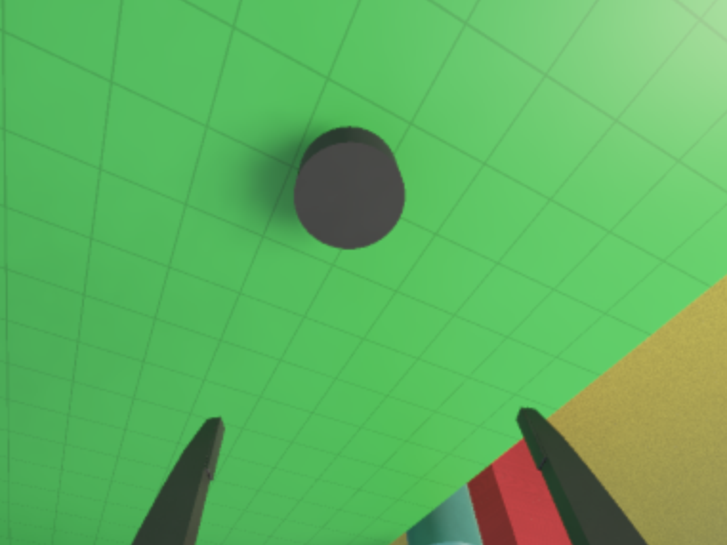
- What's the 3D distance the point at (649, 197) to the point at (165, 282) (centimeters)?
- 30 centimetres
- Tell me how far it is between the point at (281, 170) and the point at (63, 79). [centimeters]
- 11.1 centimetres
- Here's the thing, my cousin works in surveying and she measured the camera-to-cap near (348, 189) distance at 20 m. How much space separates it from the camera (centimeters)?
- That 20 m doesn't fit this picture. I'd estimate 20.4 centimetres.
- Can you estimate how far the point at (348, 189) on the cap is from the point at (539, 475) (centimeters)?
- 155.7 centimetres
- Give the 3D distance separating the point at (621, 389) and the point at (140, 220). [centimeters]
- 170.4 centimetres
